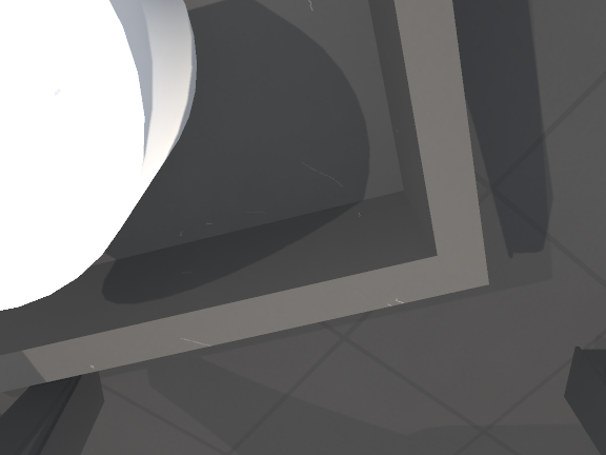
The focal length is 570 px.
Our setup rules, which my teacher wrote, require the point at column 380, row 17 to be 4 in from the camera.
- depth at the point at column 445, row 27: 3 in.
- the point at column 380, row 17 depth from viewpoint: 3 in.
